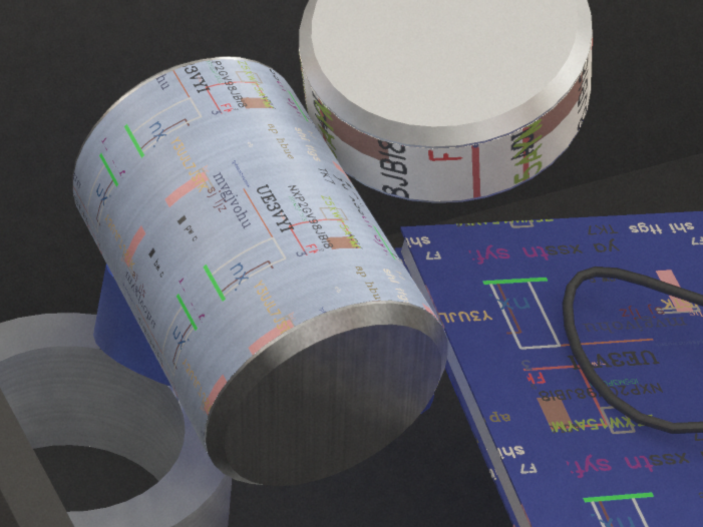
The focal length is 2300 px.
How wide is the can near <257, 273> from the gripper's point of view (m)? 0.072 m
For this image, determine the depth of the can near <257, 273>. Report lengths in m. 0.623 m
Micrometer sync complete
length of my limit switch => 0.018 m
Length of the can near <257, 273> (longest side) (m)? 0.126 m
